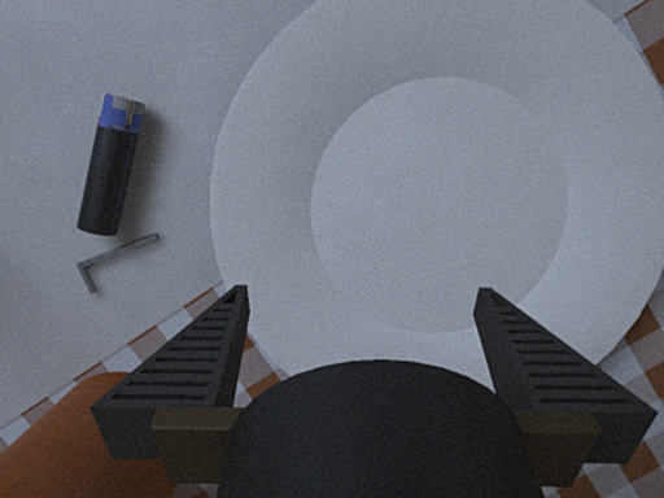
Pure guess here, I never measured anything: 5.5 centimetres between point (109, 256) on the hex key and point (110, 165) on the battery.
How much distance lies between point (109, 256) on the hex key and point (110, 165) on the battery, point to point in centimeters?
Around 4.9 centimetres
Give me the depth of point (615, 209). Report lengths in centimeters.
Around 23.7 centimetres
